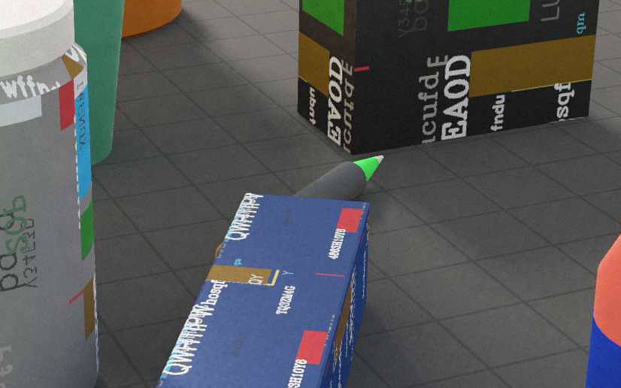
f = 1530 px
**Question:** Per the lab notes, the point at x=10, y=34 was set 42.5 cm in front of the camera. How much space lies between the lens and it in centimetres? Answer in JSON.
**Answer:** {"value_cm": 42.5}

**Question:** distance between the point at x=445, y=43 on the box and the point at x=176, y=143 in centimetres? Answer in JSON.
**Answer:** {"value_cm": 13.2}

